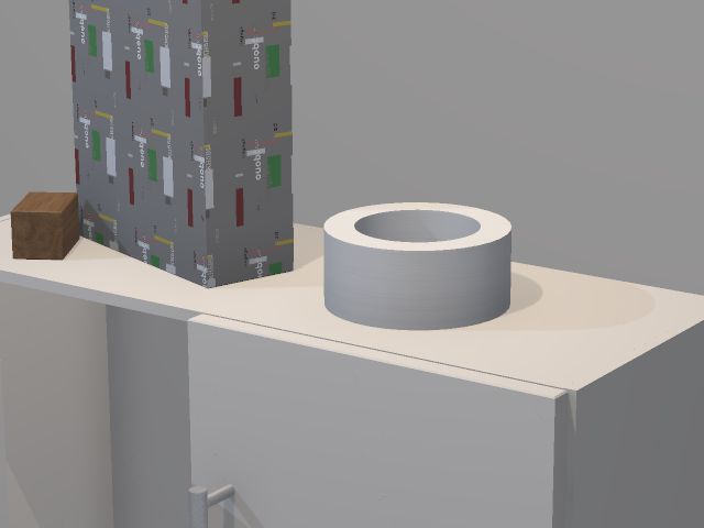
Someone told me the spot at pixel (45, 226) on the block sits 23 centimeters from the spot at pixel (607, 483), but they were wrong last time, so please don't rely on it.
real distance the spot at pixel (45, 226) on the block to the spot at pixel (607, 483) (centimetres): 42
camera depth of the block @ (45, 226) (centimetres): 143
